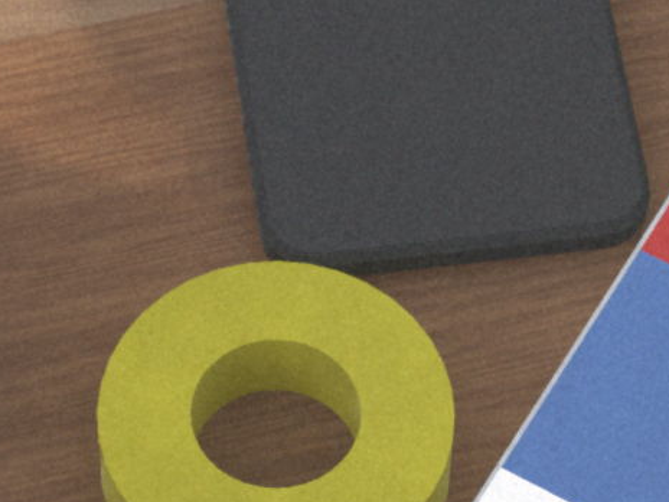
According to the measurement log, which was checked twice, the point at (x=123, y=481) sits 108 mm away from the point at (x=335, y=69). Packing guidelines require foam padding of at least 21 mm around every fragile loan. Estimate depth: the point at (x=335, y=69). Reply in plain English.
Depth: 774 mm.
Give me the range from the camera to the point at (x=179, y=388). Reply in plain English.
It's 722 mm away.
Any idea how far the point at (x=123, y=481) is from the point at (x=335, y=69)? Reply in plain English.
Based on your figure, 108 mm.
